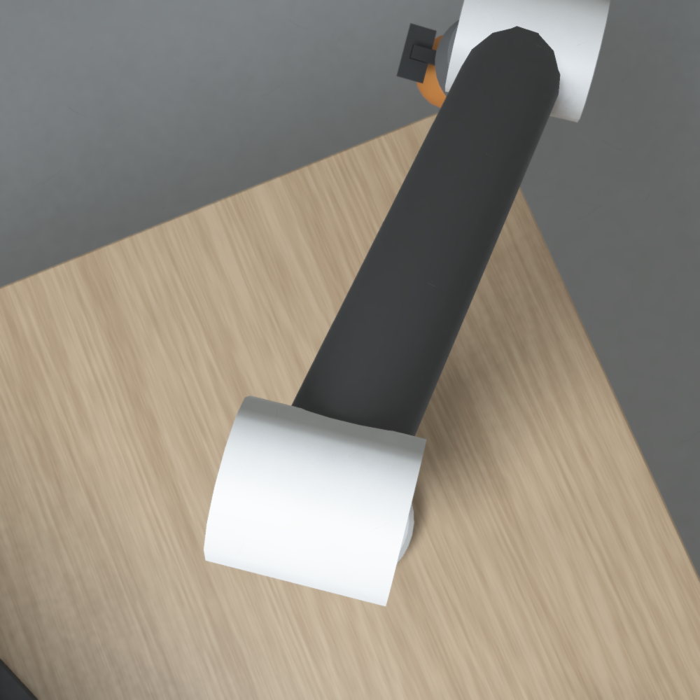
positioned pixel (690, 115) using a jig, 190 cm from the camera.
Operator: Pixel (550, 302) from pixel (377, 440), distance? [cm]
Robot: 52.6 cm
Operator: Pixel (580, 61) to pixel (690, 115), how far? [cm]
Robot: 114.6 cm
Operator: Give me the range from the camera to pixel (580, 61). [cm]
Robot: 80.5 cm
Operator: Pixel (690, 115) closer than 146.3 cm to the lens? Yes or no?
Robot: no
